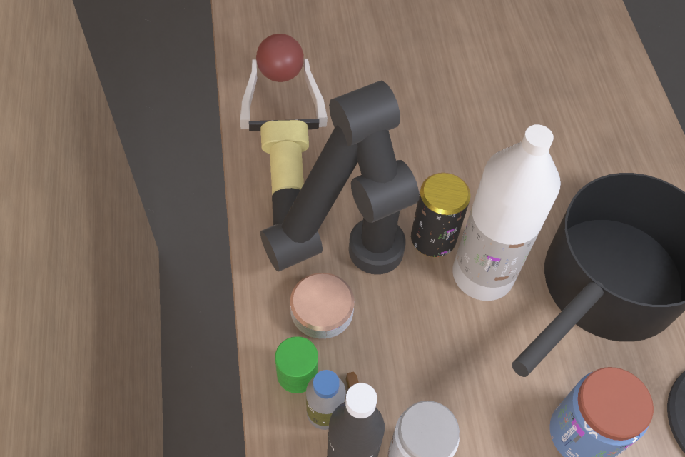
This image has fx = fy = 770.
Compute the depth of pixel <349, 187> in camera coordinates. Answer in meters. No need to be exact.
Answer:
1.16
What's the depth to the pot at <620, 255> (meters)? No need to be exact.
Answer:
1.11
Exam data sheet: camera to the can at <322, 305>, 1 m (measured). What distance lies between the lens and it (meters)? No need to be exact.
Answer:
1
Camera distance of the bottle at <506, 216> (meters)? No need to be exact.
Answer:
0.87
